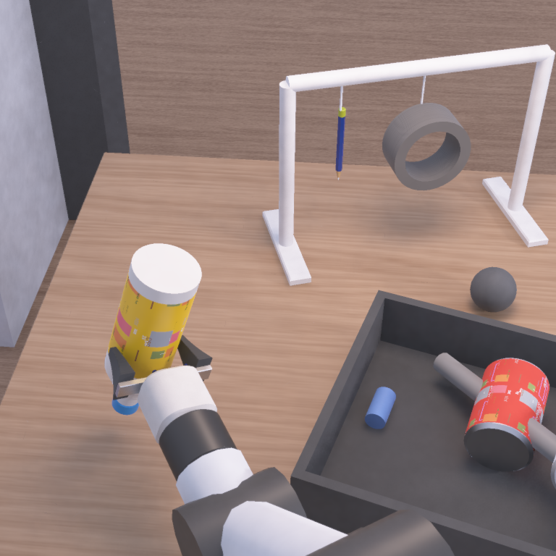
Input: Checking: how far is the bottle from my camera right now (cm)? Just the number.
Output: 89.1
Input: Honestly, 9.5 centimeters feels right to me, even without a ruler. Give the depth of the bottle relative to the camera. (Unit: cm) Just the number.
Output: 89.1
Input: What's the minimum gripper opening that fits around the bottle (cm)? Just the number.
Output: 6.6
